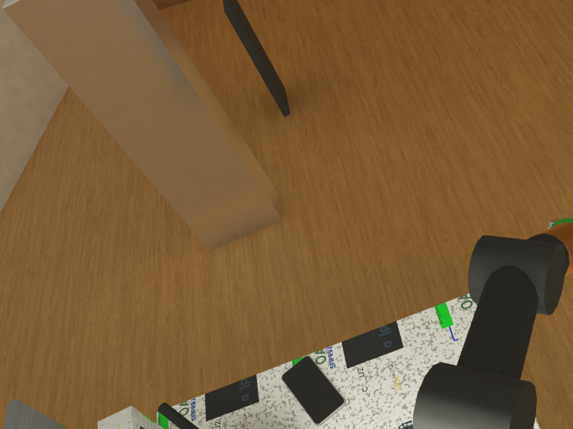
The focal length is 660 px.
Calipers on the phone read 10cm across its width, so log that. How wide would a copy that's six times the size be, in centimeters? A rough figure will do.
60cm
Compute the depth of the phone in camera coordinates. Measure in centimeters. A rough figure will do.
177cm
